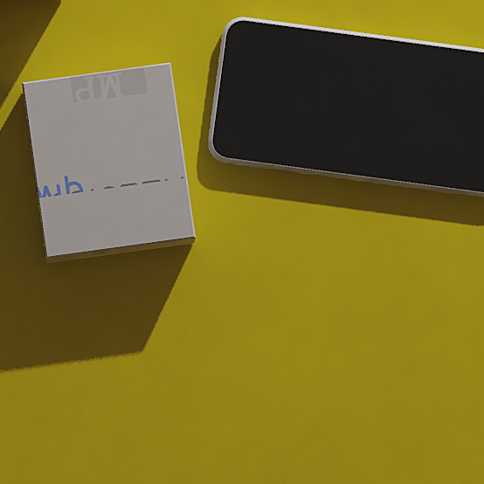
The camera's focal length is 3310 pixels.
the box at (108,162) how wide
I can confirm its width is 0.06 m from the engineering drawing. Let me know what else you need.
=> 0.06 m
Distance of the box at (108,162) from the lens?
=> 1.32 m
